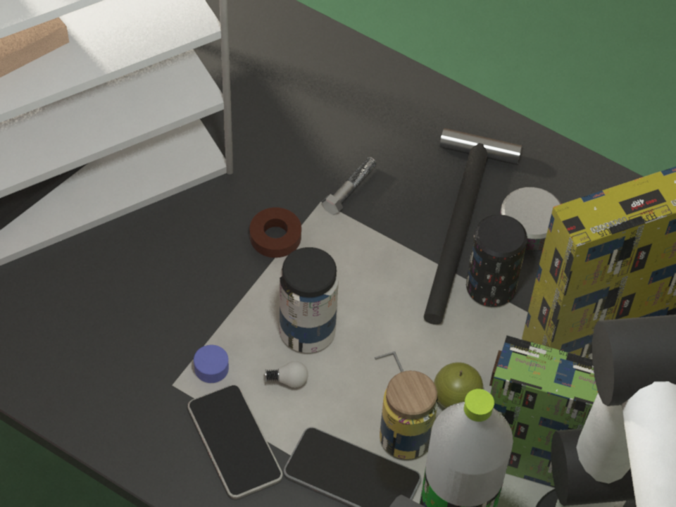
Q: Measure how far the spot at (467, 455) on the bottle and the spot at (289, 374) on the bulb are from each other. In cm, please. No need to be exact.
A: 37
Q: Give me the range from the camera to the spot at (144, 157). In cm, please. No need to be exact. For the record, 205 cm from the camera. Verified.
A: 205
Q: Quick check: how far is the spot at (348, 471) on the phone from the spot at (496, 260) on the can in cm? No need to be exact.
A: 29
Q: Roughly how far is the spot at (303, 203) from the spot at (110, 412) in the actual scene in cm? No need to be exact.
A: 37
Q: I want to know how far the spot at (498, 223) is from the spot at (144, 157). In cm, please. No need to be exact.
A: 47
